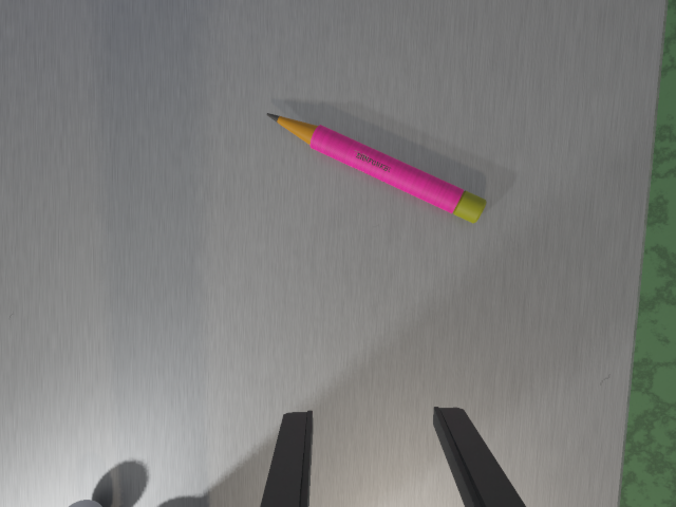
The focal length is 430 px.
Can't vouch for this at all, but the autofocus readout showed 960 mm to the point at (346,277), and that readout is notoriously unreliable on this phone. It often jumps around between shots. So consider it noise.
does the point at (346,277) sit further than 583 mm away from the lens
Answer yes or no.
no
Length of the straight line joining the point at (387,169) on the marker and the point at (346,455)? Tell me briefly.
Close to 165 mm.
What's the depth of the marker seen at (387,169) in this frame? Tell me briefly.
Somewhere near 221 mm.
